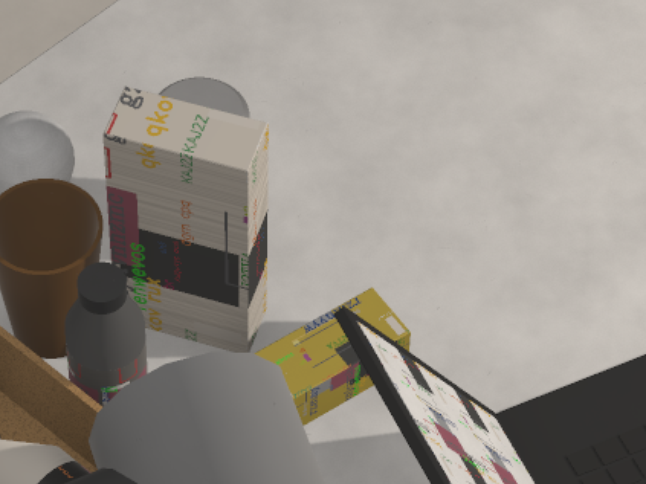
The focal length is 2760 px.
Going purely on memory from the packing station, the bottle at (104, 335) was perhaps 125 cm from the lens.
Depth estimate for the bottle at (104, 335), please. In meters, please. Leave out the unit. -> 1.69
